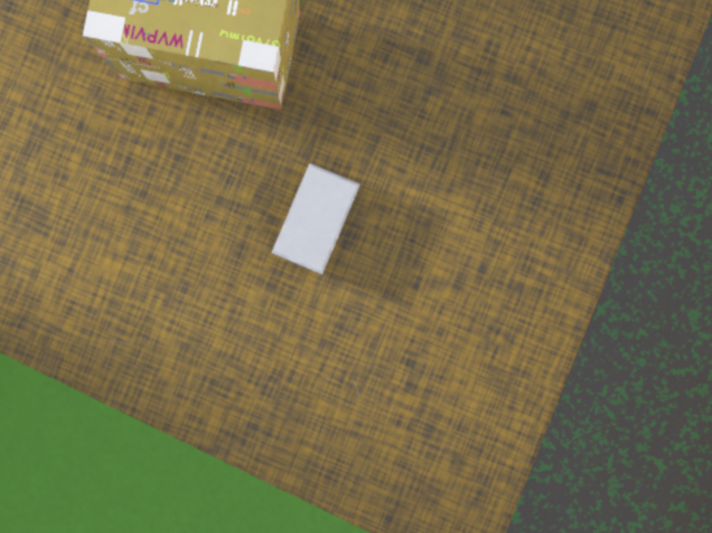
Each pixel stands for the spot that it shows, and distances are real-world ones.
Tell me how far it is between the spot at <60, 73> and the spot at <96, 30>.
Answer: roughly 182 mm
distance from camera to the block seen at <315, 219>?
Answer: roughly 997 mm
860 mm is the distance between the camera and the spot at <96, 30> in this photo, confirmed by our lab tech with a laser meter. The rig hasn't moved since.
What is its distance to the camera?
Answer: 860 mm
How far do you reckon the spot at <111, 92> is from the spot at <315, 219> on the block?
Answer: roughly 151 mm
